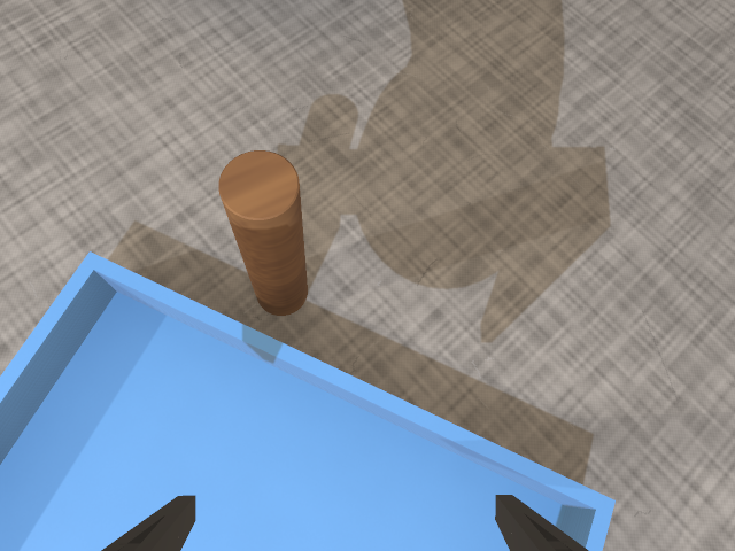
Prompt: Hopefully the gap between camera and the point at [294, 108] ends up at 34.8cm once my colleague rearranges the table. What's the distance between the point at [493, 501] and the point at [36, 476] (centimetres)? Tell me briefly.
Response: From the point at [493, 501] to the point at [36, 476] it is 16.1cm.

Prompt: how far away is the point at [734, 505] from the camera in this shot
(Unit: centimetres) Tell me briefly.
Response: The range from the camera to the point at [734, 505] is 21cm.

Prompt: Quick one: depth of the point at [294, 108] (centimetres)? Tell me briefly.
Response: Seen from the camera, the point at [294, 108] lies at a depth of 25.8cm.

